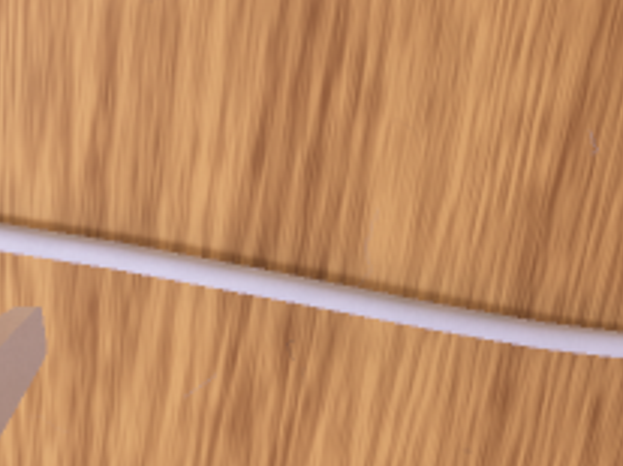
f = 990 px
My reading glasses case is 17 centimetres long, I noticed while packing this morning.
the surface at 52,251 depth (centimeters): 20.1
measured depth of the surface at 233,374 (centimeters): 21.4
